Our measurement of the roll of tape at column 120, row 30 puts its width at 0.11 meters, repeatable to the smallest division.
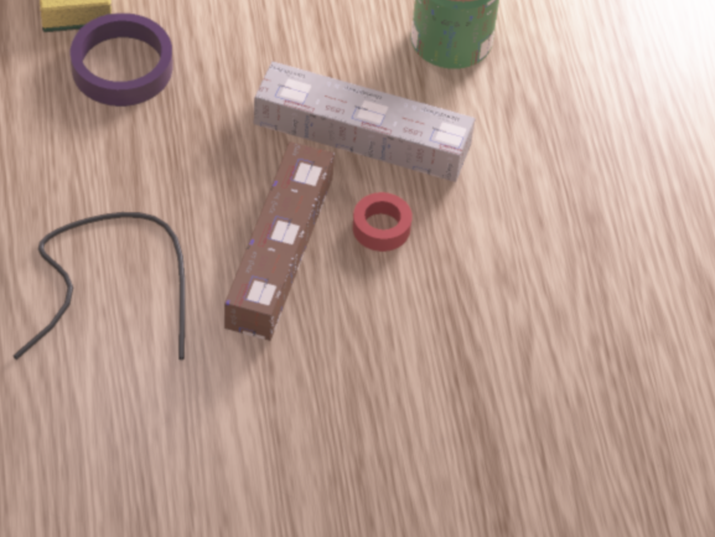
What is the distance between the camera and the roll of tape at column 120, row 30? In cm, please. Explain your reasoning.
Physical size ≈ 11.0 cm, as given
Opposite edges: (71, 59), (171, 59)
Apparent size = 171 - 71 = 100 px
Focal length ≈ 2220 px
Depth = focal length * physical size / apparent size = 2220 * 11.0 / 100 = 244.2 cm
